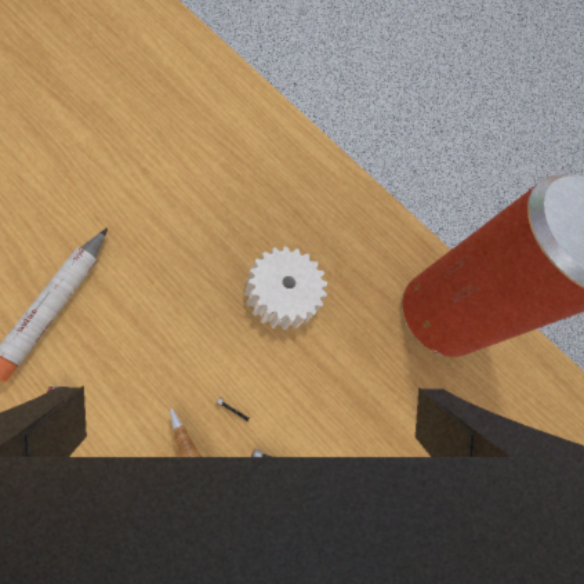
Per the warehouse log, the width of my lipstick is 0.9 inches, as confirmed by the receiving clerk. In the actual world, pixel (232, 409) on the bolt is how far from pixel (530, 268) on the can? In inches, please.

6.8 inches.

